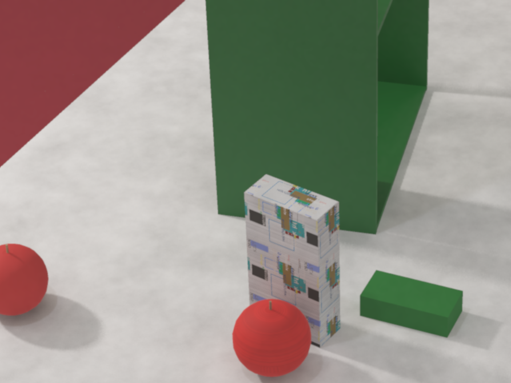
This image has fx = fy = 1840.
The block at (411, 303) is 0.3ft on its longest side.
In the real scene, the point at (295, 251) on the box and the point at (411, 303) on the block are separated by 0.4ft, point to point.
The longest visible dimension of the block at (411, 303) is 0.3ft.
